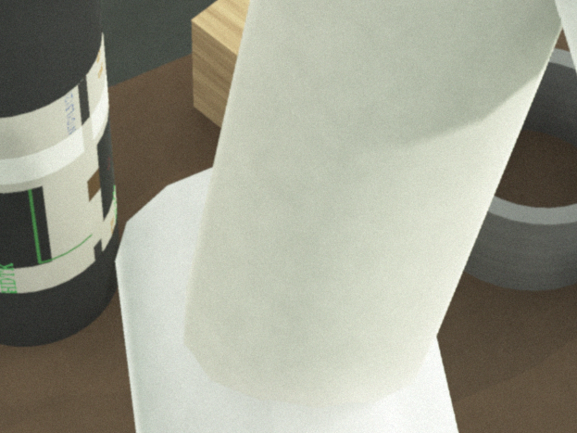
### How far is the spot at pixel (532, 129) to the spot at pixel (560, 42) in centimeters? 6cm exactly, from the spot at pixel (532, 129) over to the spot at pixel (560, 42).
6cm.

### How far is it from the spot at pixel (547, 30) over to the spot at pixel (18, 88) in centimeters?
31cm.

